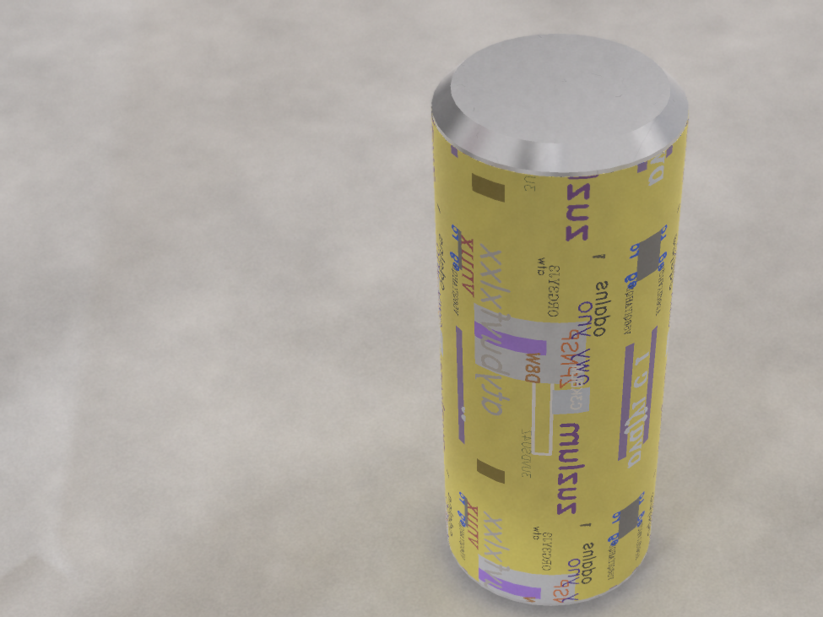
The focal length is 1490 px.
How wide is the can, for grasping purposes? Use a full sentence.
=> Edge to edge, the can spans 5.1 cm.
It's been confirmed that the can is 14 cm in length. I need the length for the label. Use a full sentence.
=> The span of the can along its longest direction is 14 cm.
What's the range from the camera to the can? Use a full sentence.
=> Relative to the camera, the can sits at a depth of 31.4 cm.
